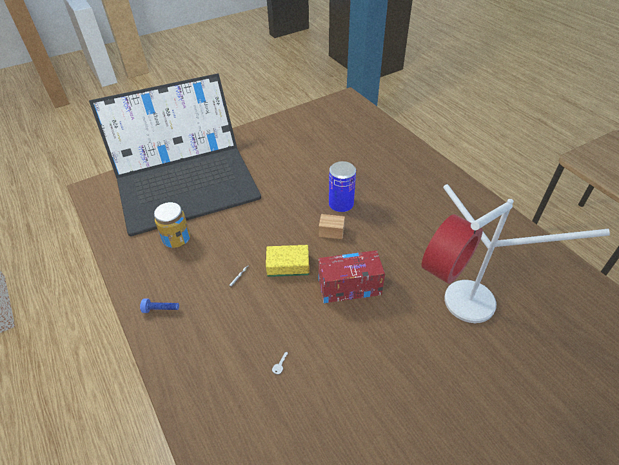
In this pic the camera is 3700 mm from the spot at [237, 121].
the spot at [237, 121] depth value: 3700 mm.
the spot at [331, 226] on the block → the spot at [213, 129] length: 600 mm.
